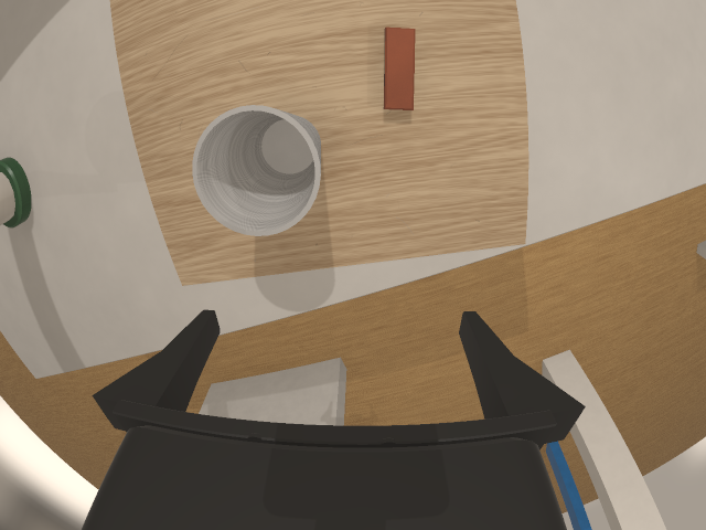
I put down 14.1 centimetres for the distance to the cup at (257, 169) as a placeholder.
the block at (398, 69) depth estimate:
22.7 centimetres.
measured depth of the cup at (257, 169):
25.2 centimetres.
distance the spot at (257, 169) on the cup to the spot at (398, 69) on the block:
13.3 centimetres.
